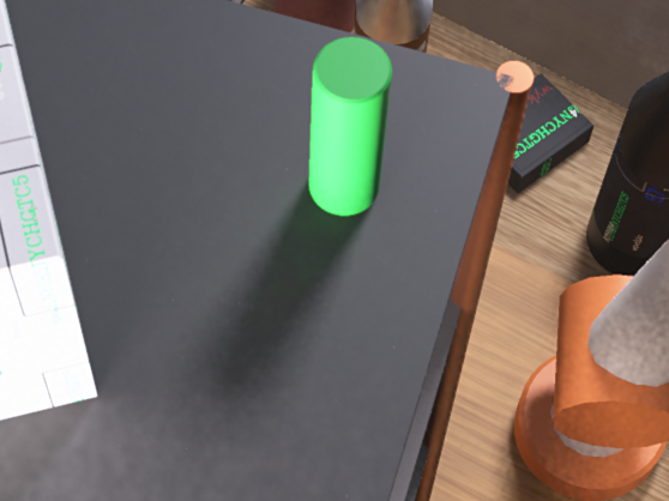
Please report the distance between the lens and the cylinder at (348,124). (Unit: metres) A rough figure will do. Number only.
0.52
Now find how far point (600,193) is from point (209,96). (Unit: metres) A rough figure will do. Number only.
0.79
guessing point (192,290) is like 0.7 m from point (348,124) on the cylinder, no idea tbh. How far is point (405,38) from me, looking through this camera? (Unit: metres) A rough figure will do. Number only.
1.35
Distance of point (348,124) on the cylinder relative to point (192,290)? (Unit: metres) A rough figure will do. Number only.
0.08
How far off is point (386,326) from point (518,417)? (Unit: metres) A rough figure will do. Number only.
0.75
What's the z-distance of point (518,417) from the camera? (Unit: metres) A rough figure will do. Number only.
1.29
